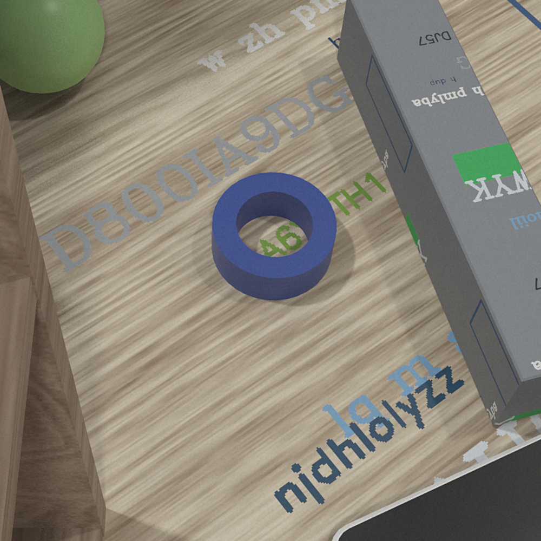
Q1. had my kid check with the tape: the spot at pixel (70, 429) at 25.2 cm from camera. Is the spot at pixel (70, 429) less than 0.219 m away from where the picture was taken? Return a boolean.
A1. False

